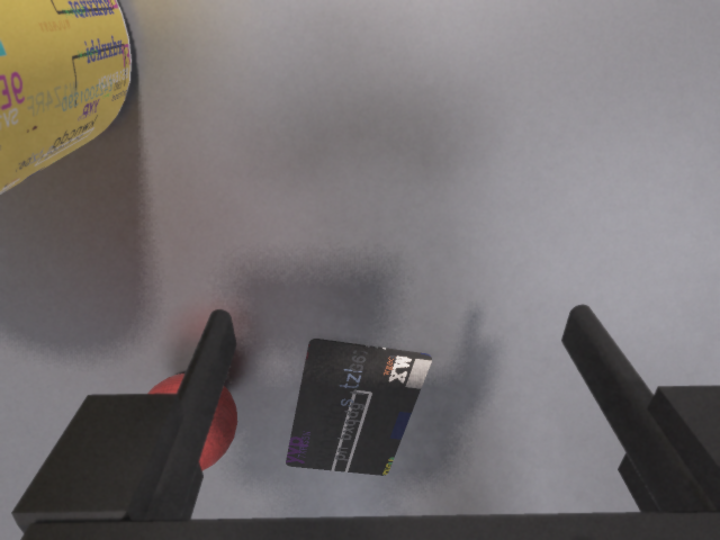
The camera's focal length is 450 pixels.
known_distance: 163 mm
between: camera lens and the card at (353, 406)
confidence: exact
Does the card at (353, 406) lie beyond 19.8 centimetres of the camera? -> No.
